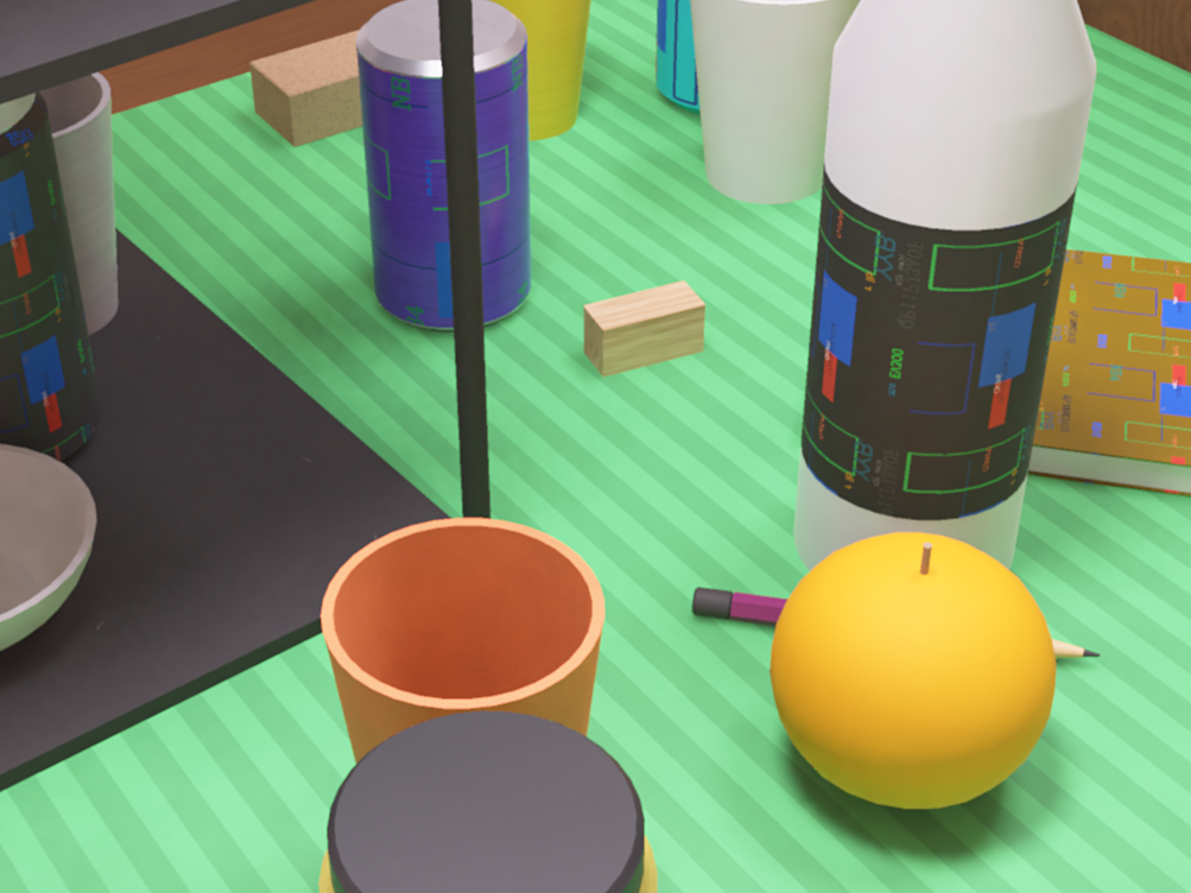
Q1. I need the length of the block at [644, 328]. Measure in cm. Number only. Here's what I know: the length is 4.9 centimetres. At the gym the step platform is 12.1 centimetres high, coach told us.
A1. 4.9

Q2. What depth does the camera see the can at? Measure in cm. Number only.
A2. 76.7

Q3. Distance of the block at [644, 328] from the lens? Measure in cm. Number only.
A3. 78.2

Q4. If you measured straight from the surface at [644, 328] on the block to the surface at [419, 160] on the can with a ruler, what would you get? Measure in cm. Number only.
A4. 10.9

